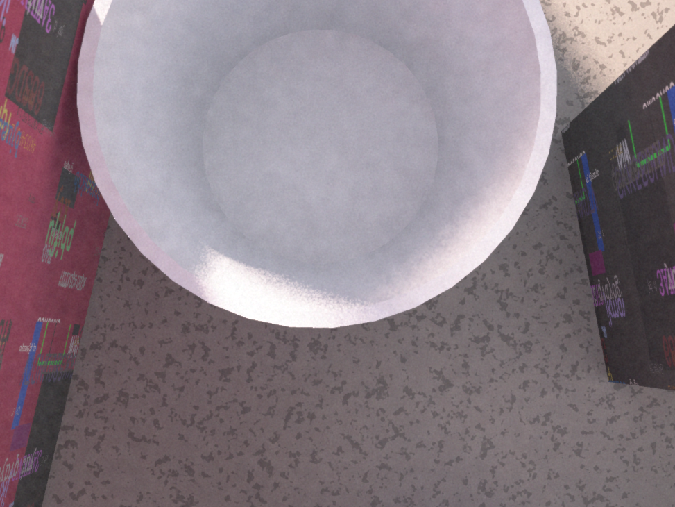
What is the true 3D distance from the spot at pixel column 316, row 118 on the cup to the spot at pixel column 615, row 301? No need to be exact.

8 cm

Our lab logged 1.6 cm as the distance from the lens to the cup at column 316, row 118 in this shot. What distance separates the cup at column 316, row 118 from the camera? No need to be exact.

About 35 cm, going by the photo. Is 1.6 cm a typo?

